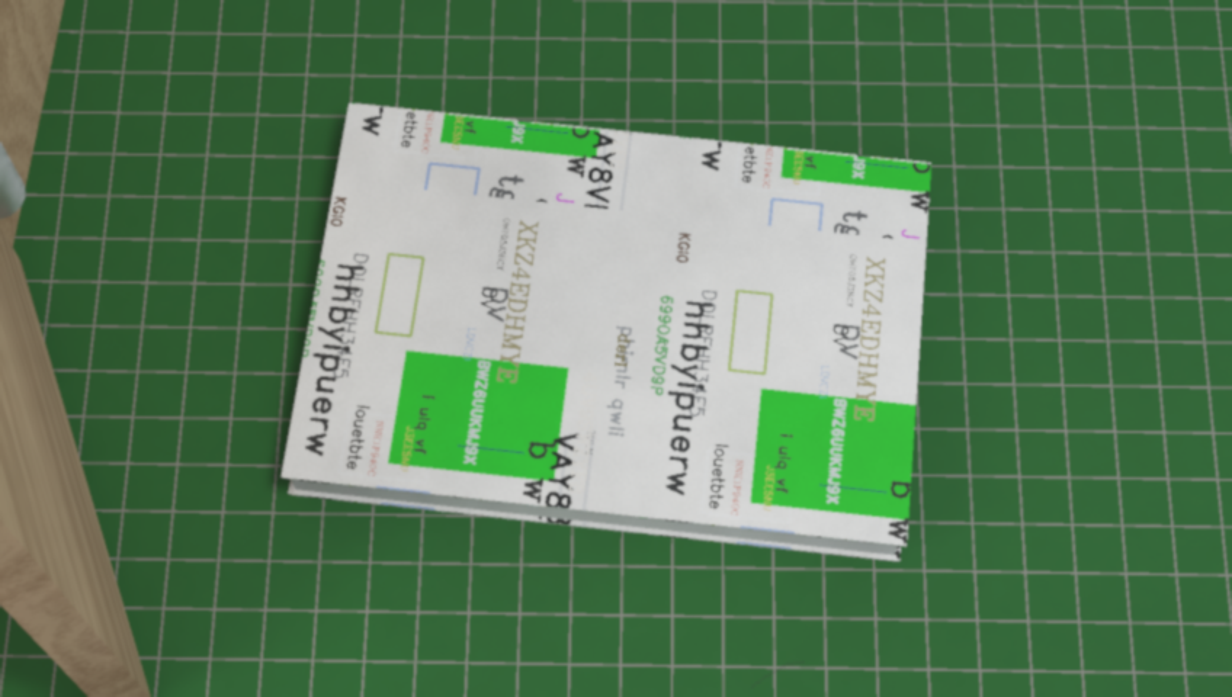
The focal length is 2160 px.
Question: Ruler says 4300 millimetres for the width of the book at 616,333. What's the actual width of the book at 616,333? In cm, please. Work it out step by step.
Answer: 4300 millimetres can't be right, so I'll go by the picture.
Depth ≈ 68.7 cm
Edges: (592, 528), (635, 132)
Apparent size = √((635 - 592)² + (528 - 132)²) = 398 px
Physical size = depth × apparent size / focal length = 68.7 × 398 / 2160 = 12.7 cm
